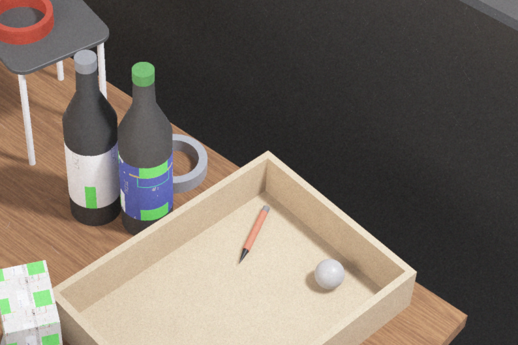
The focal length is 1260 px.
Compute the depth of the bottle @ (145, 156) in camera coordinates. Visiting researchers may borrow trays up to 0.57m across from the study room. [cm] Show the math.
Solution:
True size ≈ 7.4 cm
Edges: (118, 149), (172, 149)
Size in the image = 172 − 118 = 54 px
Depth = focal length × true size ÷ size in the image = 1260 × 7.4 ÷ 54 = 172.7 cm
